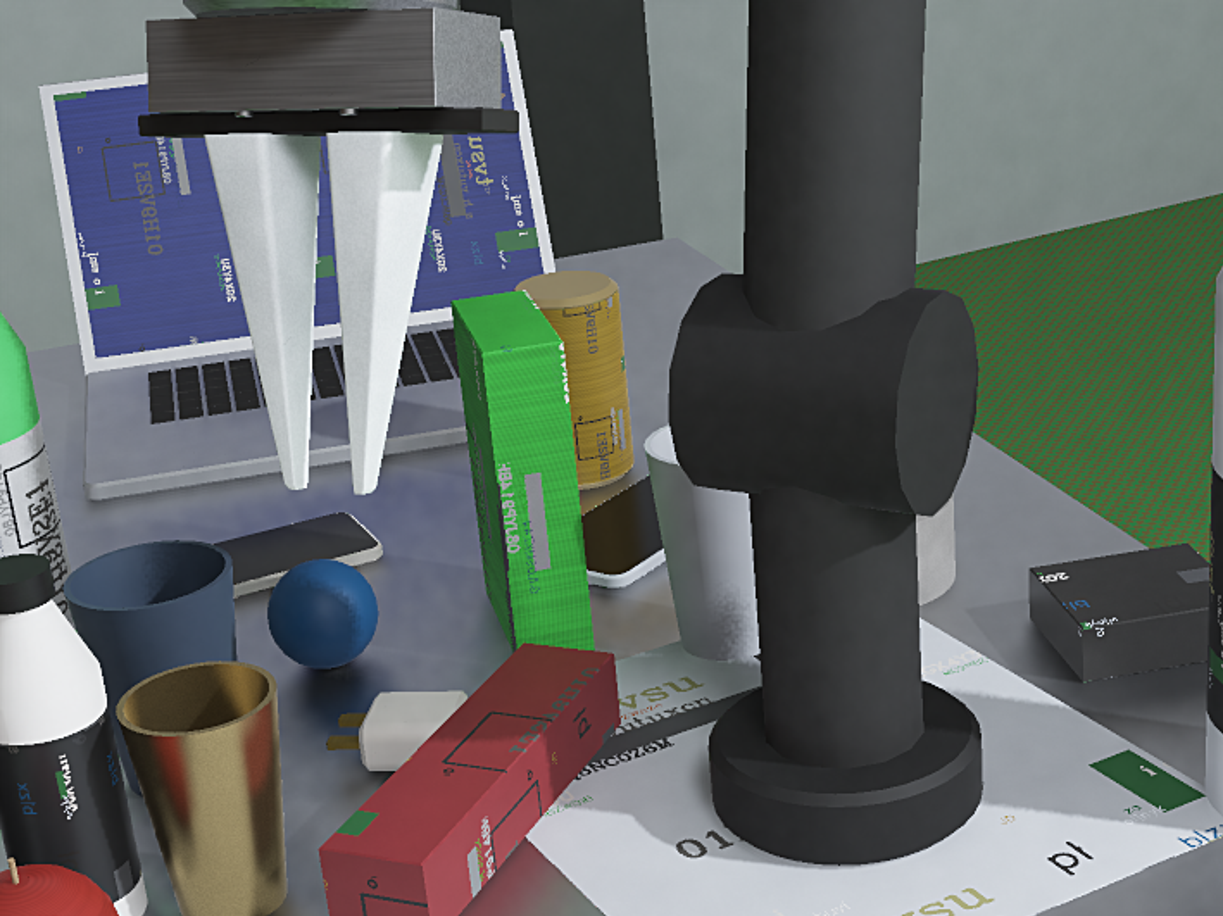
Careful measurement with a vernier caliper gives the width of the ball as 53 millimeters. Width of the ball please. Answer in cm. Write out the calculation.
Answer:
Physical size = 5.3 cm (given)
Answer: 5.3 cm
